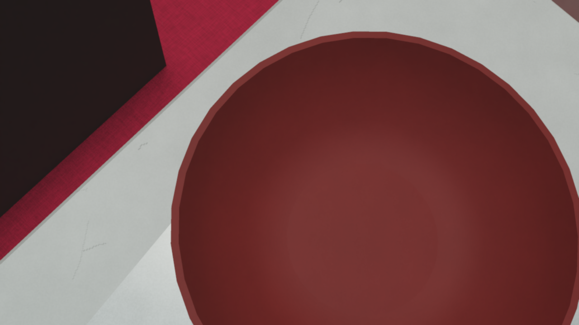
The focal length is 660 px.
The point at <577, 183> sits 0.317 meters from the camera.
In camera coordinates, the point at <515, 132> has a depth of 0.284 meters.
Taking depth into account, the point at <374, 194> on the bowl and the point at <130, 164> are 0.112 meters apart.
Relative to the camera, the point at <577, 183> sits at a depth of 0.317 meters.
